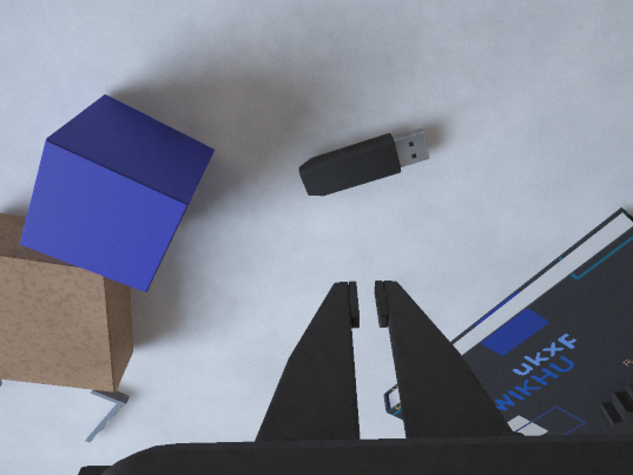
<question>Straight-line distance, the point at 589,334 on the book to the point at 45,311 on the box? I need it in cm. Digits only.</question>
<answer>25.8</answer>
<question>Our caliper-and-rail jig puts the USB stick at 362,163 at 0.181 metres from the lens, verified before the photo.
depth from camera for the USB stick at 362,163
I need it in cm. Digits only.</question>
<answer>18.1</answer>
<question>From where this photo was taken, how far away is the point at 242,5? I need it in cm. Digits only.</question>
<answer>15.7</answer>
